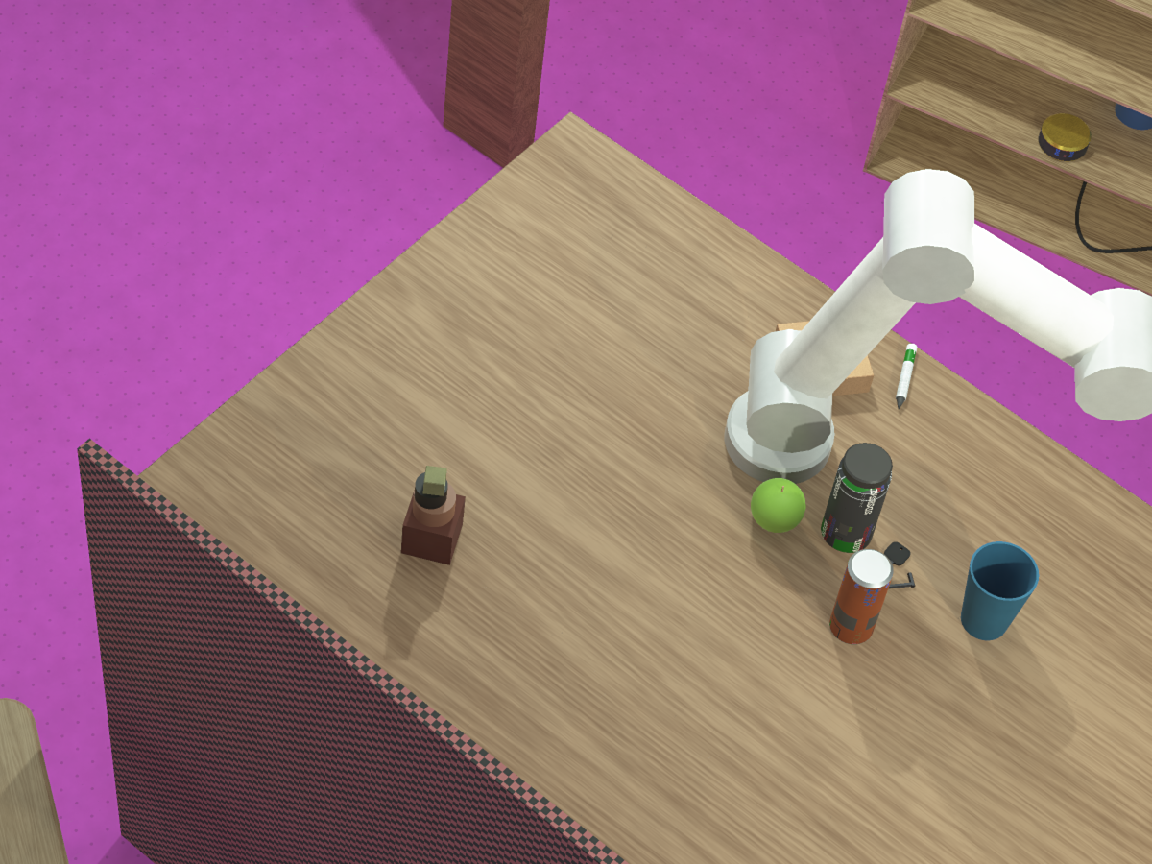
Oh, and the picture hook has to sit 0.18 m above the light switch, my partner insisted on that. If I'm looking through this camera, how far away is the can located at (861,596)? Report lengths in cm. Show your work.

Real span ≈ 5.2 cm
Opposite edges: (839, 589), (882, 604)
Span in pixels = √((882 − 839)² + (604 − 589)²) = 46 px
Focal length ≈ 2640 px
Distance from the camera = focal length × real span / span in pixels = 2640 × 5.2 / 46 = 298.4 cm
